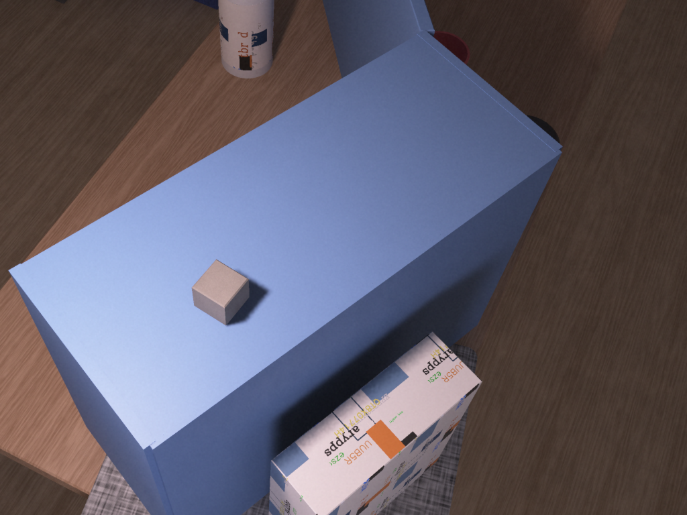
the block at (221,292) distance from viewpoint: 560 mm.
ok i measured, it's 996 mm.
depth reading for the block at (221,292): 996 mm.
